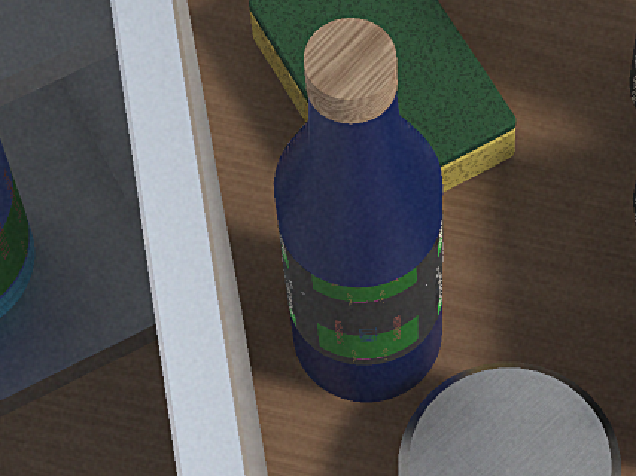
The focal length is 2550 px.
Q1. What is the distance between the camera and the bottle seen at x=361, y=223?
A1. 34.6 inches

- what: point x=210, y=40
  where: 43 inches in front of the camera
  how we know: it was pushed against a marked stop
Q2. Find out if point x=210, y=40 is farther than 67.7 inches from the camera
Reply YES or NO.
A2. NO

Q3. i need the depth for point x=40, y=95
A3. 42 inches

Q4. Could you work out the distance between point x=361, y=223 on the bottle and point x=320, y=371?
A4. 5.4 inches

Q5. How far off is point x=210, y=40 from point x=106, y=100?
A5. 5.9 inches

